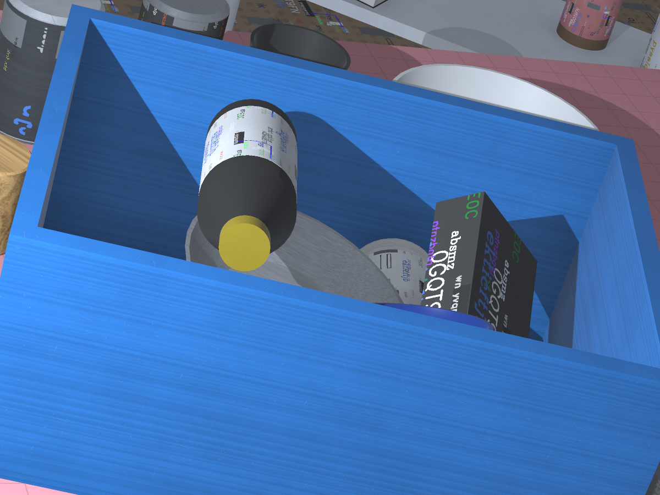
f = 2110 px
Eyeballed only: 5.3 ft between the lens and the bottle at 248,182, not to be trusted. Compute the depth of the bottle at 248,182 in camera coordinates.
4.1 ft
